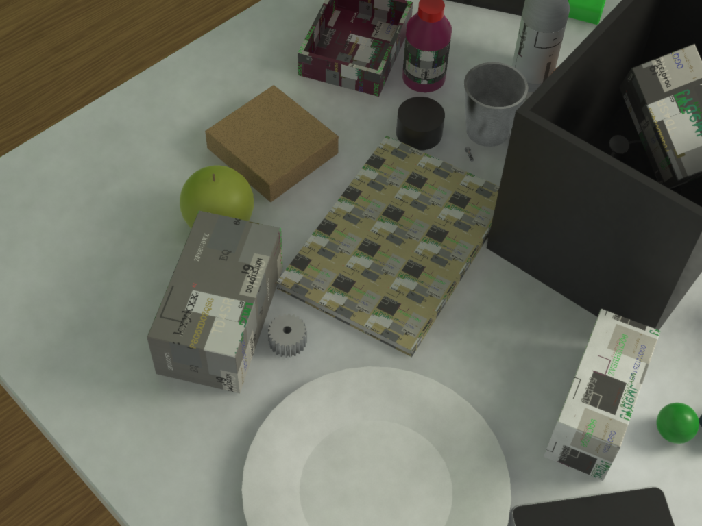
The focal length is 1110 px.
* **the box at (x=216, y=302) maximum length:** 17 cm.
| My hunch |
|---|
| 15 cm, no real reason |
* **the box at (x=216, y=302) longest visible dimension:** 17 cm.
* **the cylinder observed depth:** 127 cm.
